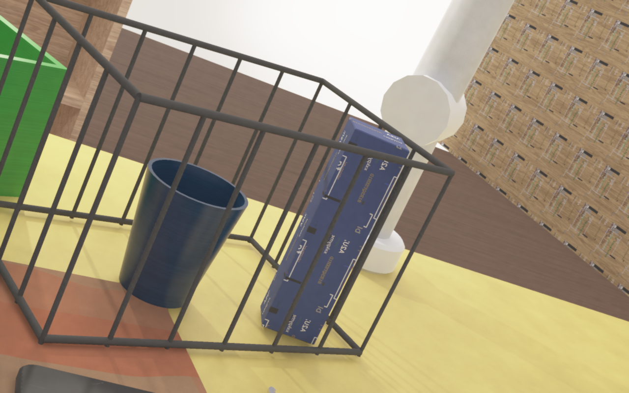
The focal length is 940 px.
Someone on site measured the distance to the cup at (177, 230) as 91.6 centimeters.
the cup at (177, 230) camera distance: 91.6 centimeters.
